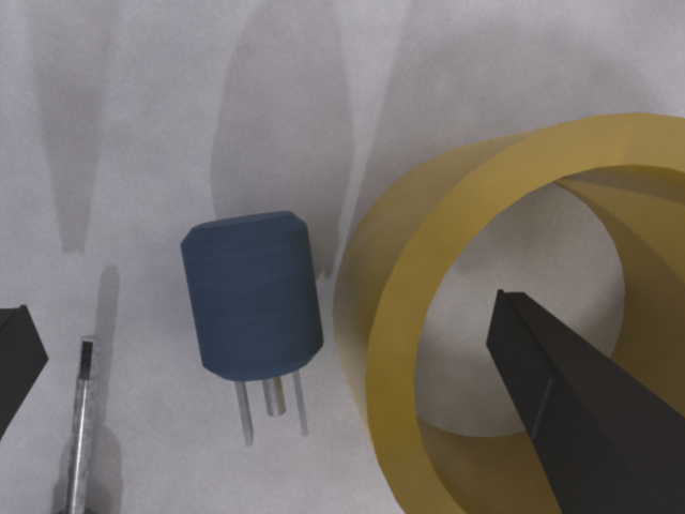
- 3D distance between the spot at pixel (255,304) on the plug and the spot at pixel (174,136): 5.5cm.
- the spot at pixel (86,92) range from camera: 11.8cm.
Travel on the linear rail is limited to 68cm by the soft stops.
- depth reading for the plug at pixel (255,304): 9.4cm.
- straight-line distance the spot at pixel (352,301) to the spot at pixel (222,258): 3cm.
